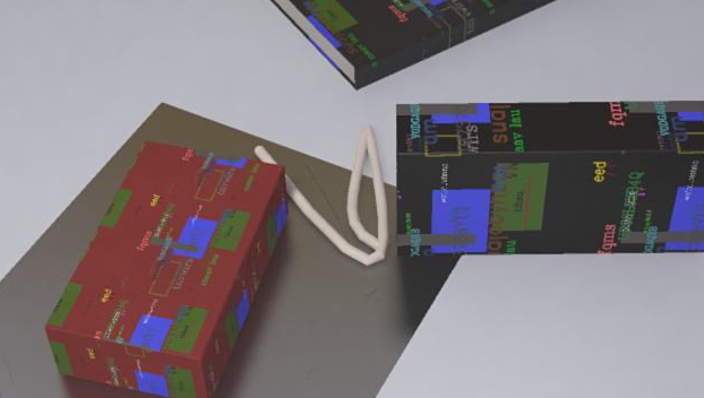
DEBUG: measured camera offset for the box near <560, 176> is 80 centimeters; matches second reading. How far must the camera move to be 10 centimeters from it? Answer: 70 centimeters
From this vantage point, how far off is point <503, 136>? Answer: 79.4 centimeters
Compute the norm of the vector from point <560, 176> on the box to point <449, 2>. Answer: 24.1 centimeters
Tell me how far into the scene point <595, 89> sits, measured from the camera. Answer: 95.7 centimeters
